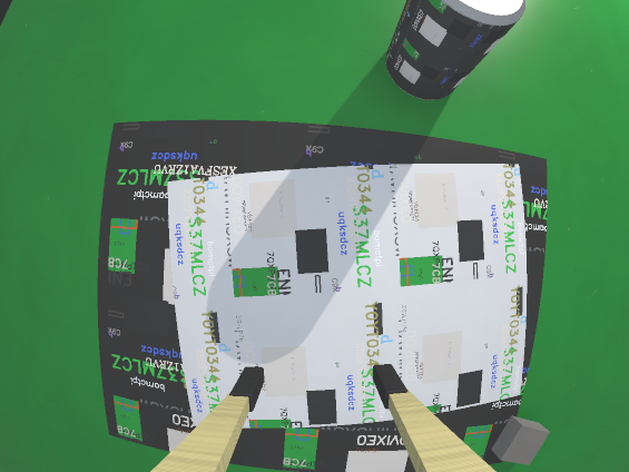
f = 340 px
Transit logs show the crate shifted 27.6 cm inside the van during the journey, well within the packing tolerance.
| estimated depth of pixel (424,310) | 25.6 cm |
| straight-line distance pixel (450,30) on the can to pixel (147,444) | 40.2 cm |
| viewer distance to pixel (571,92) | 26 cm |
